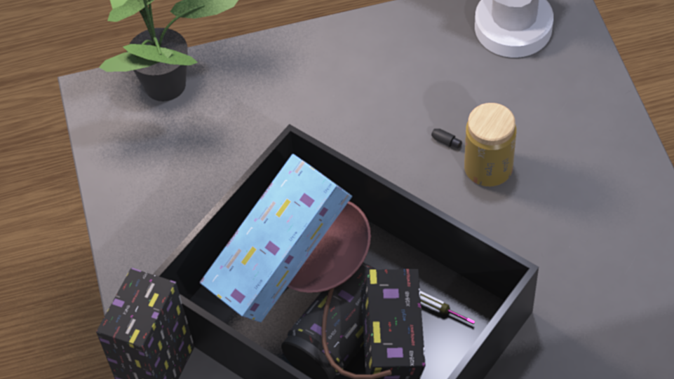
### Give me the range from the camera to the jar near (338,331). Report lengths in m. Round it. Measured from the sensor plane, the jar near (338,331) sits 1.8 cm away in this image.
I think there's been a mix-up: it looks like 1.8 m, not 1.8 cm.

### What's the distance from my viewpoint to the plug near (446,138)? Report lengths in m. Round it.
2.1 m.

